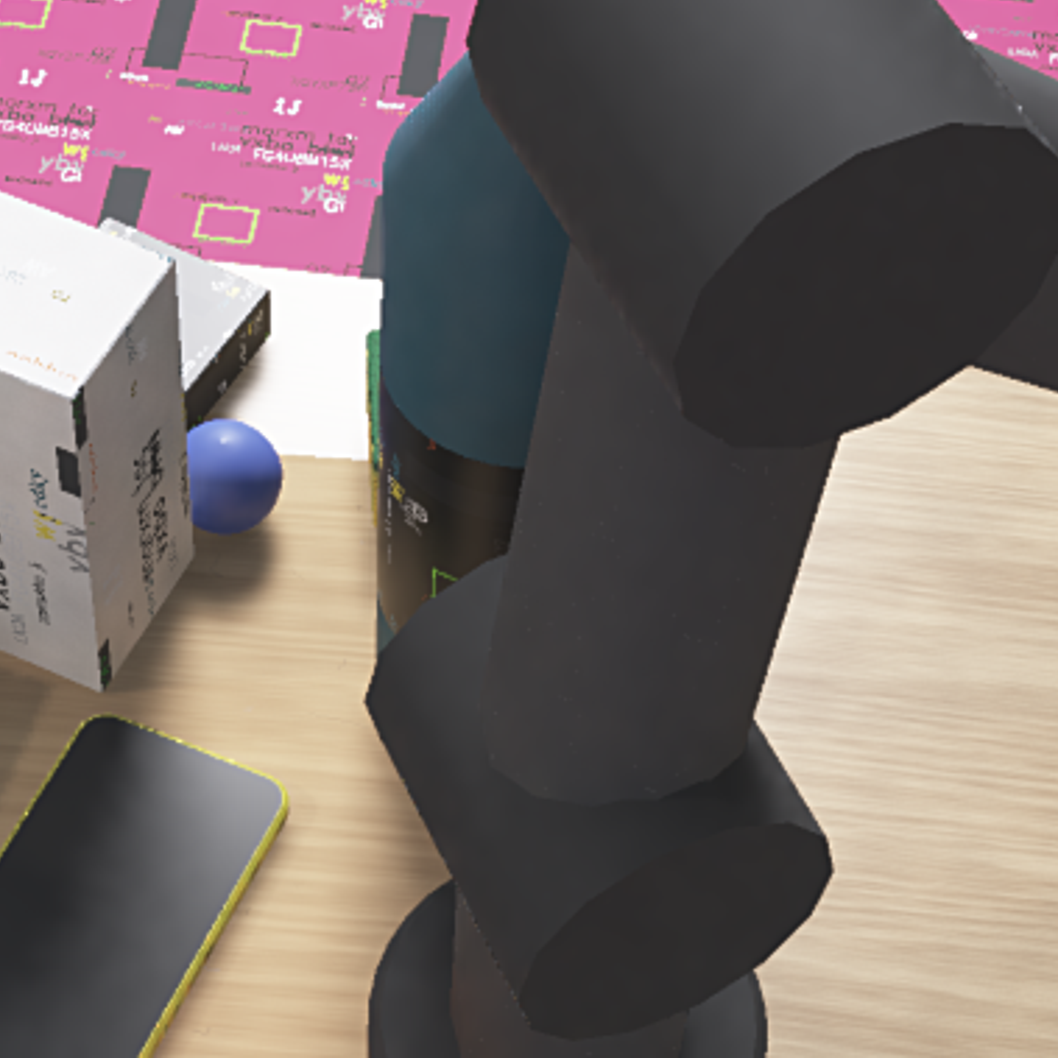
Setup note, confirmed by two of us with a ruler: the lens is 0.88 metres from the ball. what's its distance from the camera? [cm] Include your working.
Distance ≈ 88.0 cm (from the question)
No estimate is needed, so the answer is 88.0 cm.
